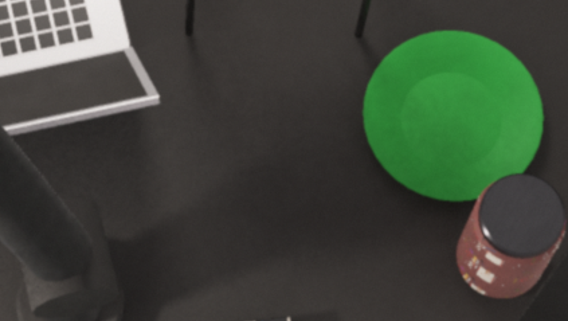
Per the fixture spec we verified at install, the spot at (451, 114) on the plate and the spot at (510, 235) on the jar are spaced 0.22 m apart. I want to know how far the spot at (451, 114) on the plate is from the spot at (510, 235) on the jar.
0.22 m
